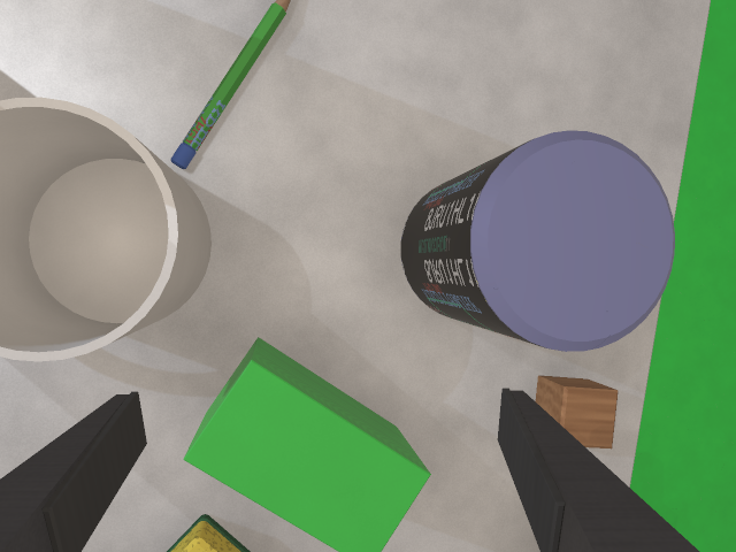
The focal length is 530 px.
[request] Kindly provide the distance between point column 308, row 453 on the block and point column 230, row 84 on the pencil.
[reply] around 17.2 cm
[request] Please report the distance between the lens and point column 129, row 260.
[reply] around 25.1 cm
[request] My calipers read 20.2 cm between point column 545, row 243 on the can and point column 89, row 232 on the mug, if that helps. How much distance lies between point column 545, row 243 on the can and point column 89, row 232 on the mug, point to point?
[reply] 20.2 cm
